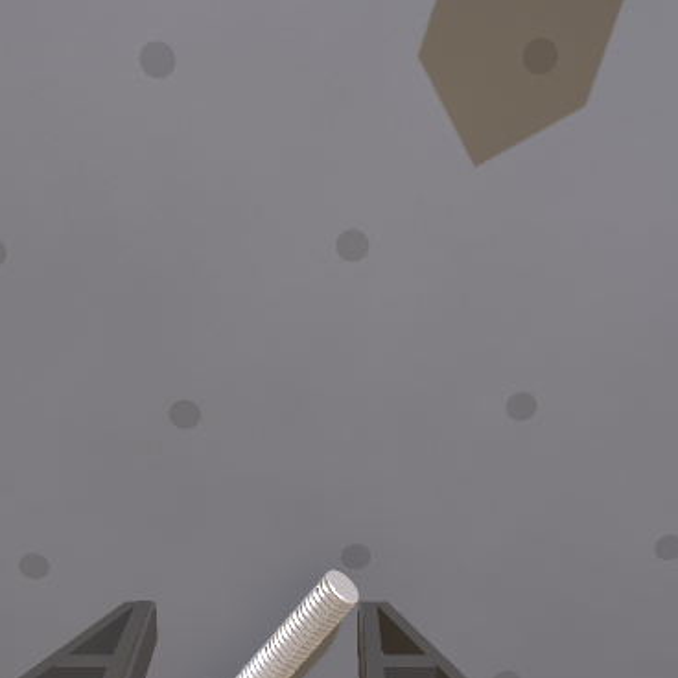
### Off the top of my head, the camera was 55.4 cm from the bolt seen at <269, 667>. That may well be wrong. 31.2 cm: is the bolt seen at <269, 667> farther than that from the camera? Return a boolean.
false

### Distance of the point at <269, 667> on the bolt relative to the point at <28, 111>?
11.1 cm

